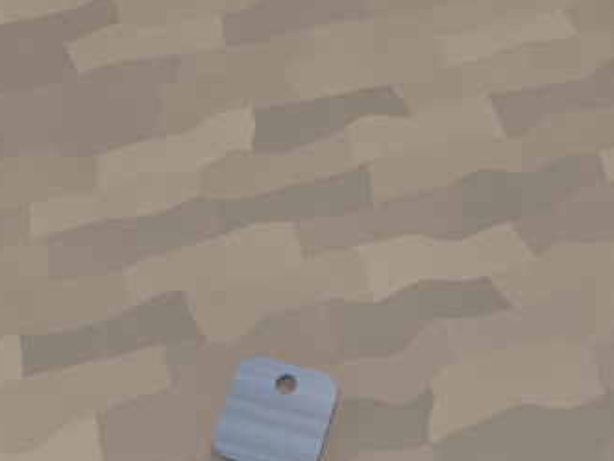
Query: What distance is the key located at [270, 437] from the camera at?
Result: 178 millimetres
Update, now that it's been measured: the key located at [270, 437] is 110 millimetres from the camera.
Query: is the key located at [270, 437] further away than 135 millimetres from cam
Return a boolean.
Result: False
